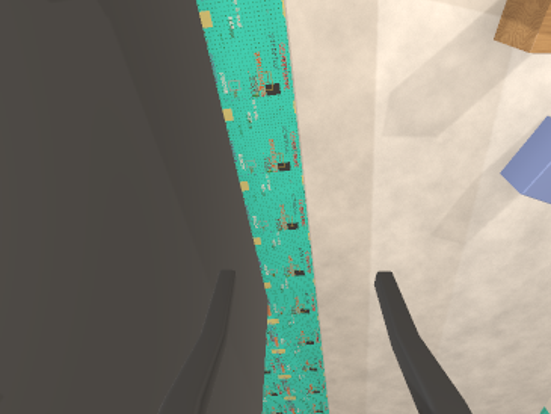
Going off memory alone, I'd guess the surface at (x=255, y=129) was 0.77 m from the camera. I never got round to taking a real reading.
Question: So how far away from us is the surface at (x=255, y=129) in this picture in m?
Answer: 1.06

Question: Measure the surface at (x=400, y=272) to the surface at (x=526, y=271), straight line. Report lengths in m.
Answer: 0.21

